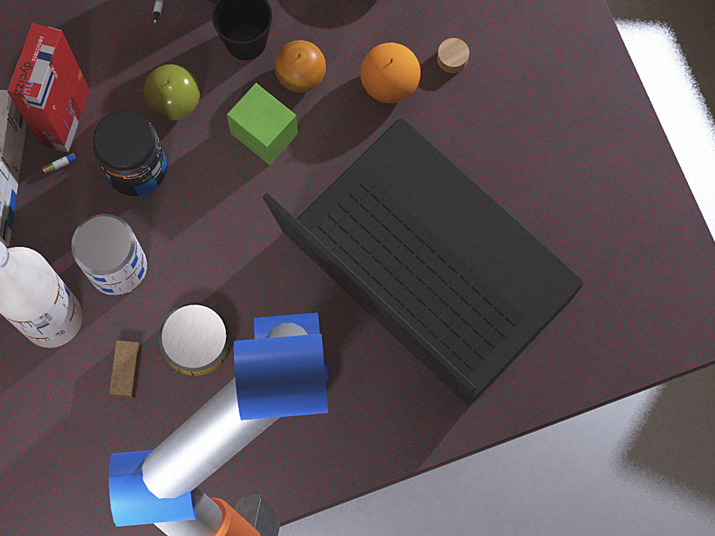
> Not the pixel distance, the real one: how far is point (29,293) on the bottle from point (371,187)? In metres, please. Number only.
0.46
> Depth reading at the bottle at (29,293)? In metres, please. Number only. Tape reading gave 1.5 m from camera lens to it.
1.5
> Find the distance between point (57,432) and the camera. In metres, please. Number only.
1.68
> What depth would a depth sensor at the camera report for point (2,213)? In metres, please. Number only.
1.69
